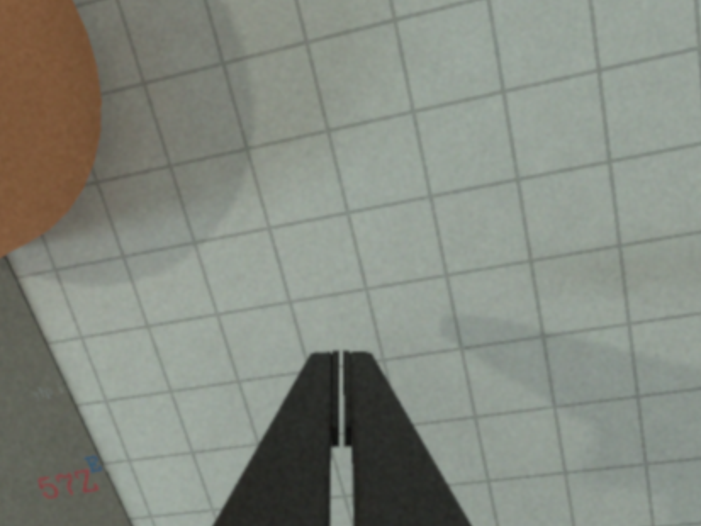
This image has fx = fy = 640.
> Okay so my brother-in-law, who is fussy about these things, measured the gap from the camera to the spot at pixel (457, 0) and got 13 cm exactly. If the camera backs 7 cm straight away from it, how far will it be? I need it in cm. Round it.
20 cm
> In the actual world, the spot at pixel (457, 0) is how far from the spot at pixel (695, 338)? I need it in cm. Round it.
9 cm
